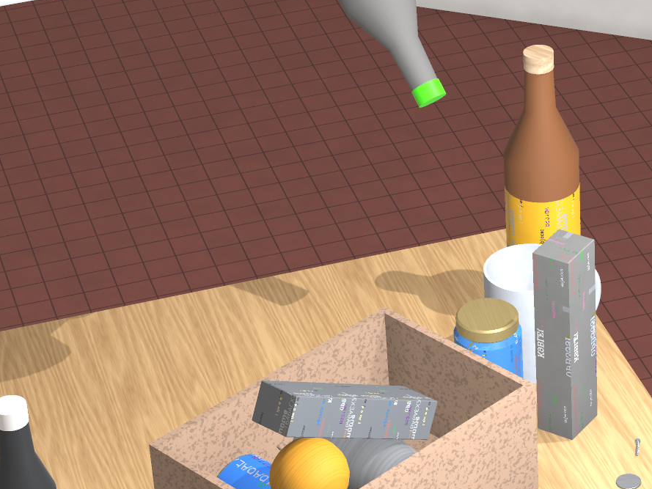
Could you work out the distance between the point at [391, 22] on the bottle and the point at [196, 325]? ~0.4 metres.
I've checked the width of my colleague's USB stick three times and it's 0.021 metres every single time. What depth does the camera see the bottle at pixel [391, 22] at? ~2.77 metres.
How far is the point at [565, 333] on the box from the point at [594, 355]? ~0.07 metres.
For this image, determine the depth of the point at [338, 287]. ~2.98 metres.
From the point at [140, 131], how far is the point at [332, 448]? ~2.42 metres.
